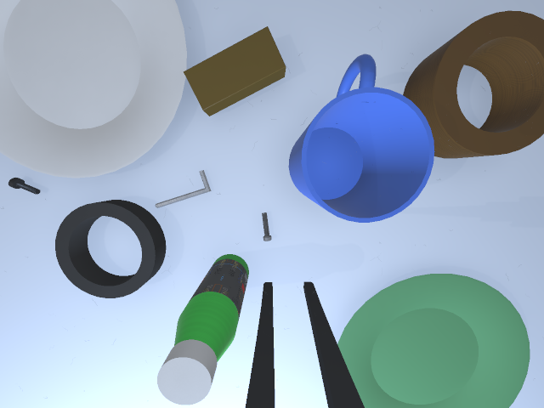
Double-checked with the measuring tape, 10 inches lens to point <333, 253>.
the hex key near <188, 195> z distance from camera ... 9 inches
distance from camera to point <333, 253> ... 10 inches
